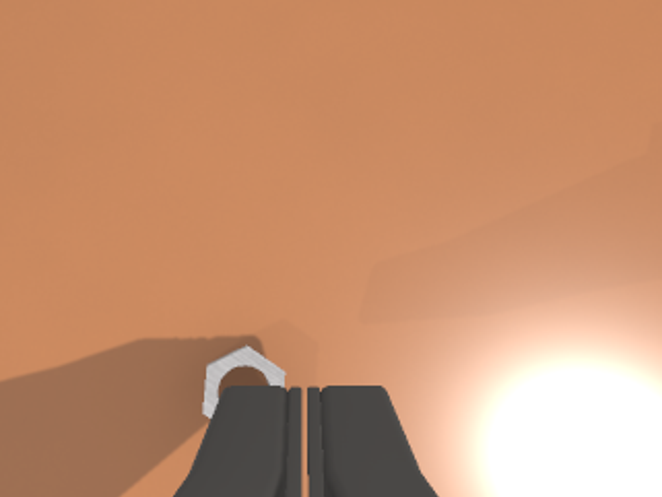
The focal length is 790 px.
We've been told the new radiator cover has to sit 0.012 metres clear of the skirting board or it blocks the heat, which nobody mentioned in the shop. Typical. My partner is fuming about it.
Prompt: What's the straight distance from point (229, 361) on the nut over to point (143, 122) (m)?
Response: Around 0.045 metres, point to point.

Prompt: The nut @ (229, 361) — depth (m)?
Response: The camera is 0.129 metres from the nut @ (229, 361).

